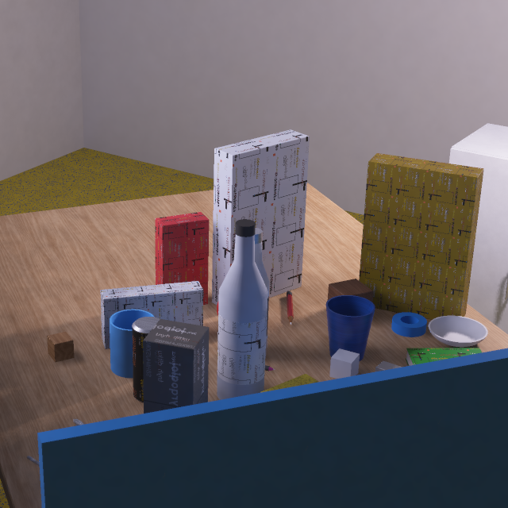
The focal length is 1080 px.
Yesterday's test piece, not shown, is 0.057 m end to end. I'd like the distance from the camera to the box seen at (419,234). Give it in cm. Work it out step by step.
True span ≈ 28.6 cm
Opposite edges: (407, 311), (426, 160)
Span in pixels = √((426 - 407)² + (311 - 160)²) = 152 px
Distance = focal length · true span / span in pixels = 1080 · 28.6 / 152 = 203.2 cm
